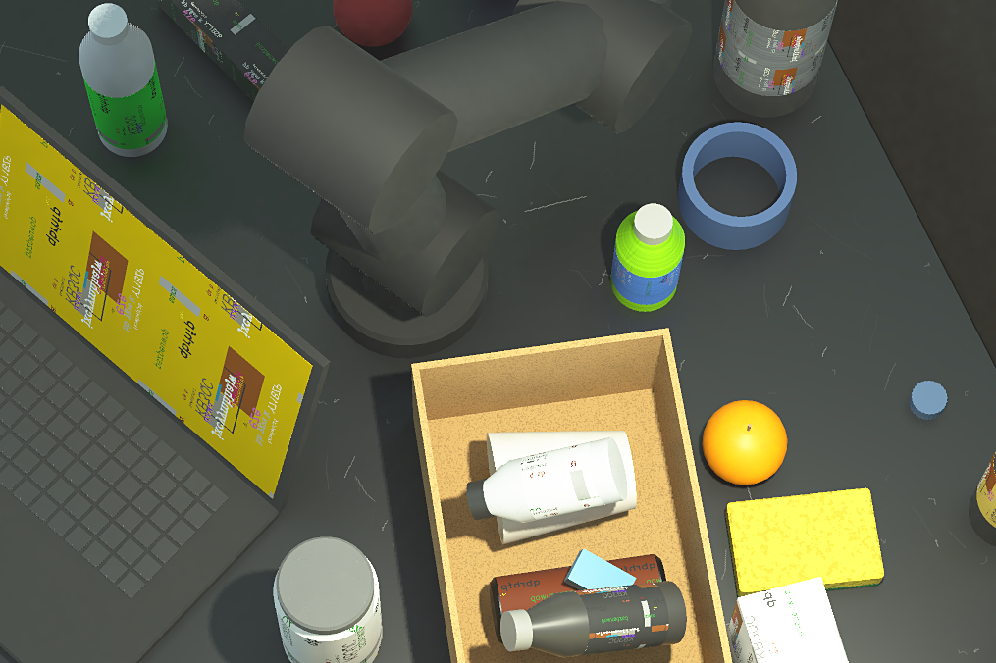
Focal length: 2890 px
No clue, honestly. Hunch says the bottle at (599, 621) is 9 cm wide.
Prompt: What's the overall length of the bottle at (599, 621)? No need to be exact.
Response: 14 cm

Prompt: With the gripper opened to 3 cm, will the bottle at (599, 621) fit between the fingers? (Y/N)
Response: N

